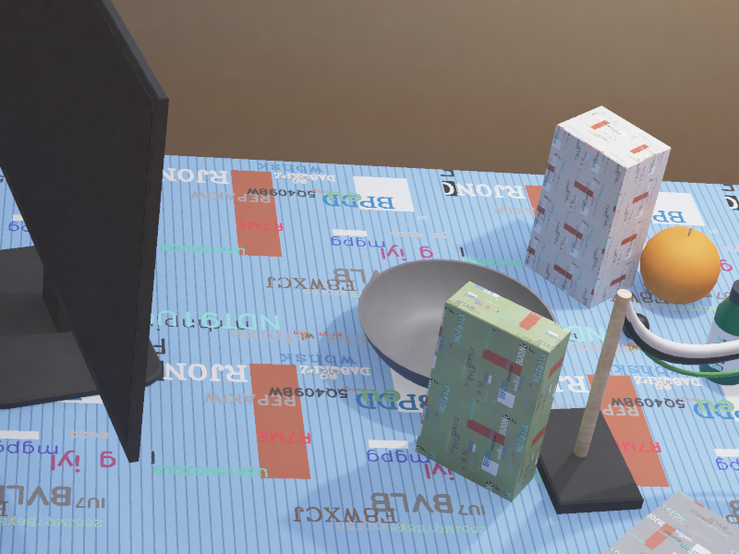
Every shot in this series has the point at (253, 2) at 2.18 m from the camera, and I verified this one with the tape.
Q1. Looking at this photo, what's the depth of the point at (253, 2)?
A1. 2.18 m

